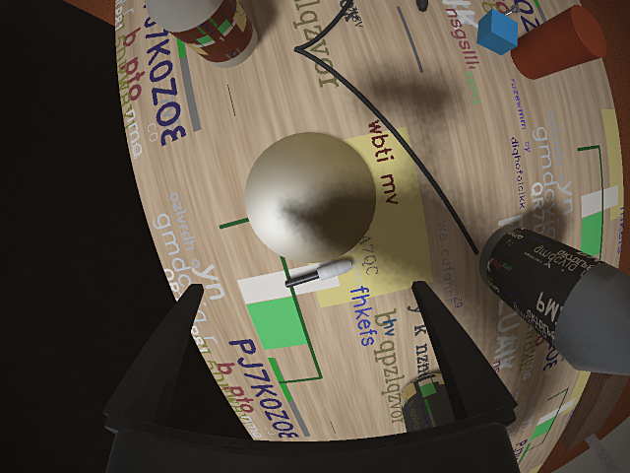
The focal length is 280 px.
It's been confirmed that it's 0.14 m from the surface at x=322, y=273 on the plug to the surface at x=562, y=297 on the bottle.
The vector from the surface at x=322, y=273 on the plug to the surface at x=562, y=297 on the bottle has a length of 0.14 m.
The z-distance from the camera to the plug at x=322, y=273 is 0.175 m.
